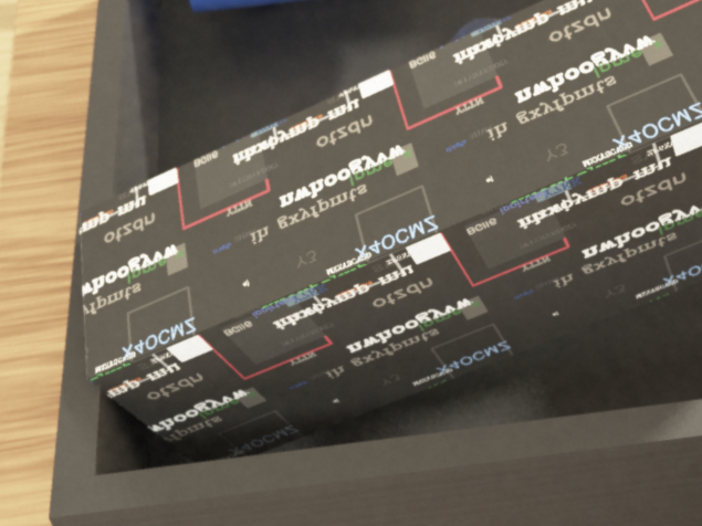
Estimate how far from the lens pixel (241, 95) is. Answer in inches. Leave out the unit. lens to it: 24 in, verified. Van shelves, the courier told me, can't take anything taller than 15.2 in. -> 24
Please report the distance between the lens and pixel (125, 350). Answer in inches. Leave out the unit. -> 14.3
